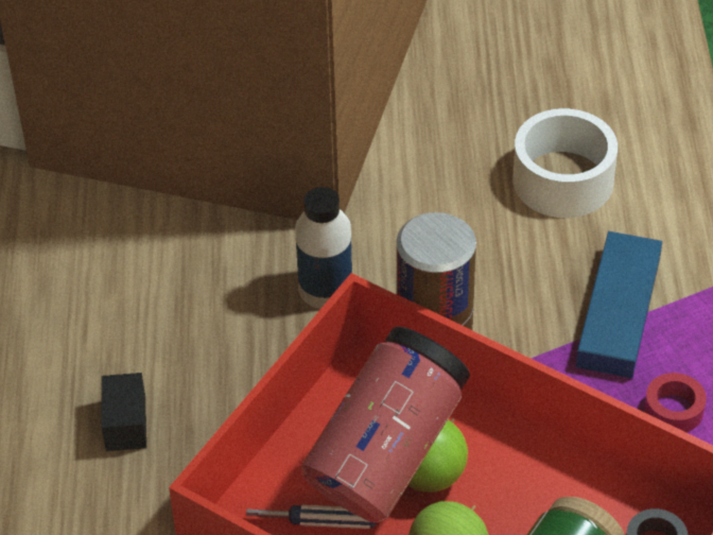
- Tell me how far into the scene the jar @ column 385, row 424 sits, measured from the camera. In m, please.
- approximately 1.55 m
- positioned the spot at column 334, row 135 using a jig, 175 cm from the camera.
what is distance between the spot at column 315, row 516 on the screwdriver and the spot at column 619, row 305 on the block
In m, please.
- approximately 0.33 m
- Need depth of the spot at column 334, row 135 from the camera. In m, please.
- 1.75 m
